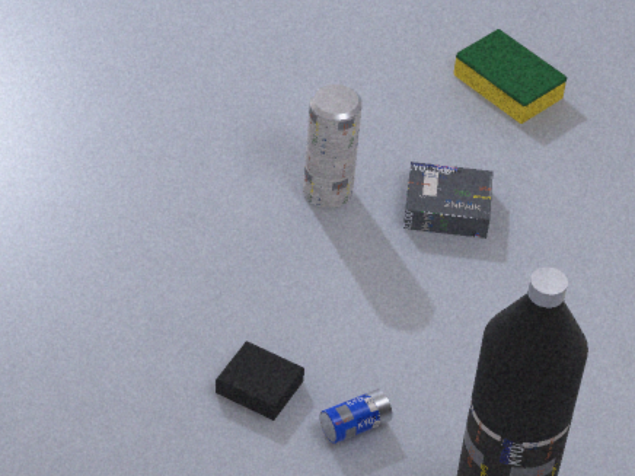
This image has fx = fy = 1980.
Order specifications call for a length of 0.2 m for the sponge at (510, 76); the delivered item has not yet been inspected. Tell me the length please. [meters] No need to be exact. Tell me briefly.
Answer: The overall length of the sponge at (510, 76) works out to 0.1 m.
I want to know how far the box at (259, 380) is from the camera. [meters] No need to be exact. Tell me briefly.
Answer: The camera sees the box at (259, 380) at a depth of 1.9 m.
